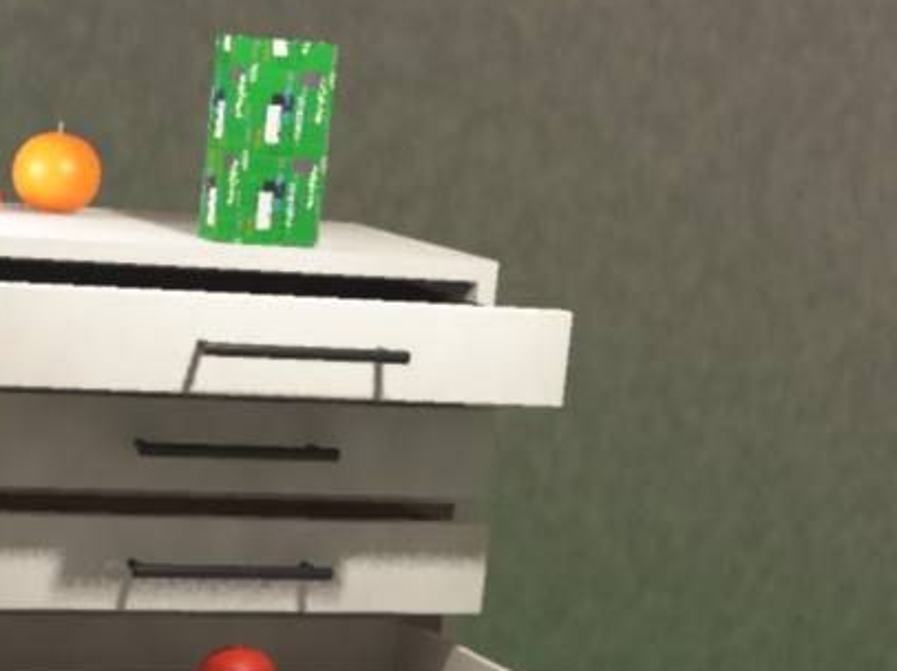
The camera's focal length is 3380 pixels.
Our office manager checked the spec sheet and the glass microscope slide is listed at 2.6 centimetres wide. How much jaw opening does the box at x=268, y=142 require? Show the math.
Depth ≈ 273.8 cm
Edge pixels: (209, 136), (326, 148)
Size in the image = √((326 - 209)² + (148 - 136)²) = 118 px
Actual size = depth × size in the image / focal length = 273.8 × 118 / 3380 = 9.6 cm
